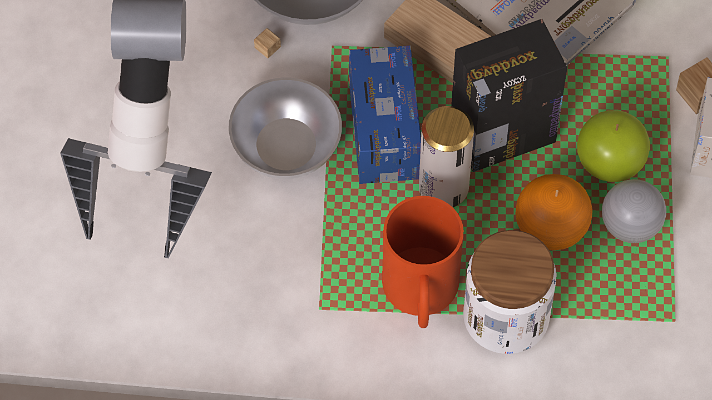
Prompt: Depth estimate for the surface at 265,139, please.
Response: 263 cm.

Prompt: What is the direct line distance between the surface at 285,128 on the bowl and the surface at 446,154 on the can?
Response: 23 cm.

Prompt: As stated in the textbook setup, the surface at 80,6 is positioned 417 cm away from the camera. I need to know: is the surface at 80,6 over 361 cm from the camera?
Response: Yes.

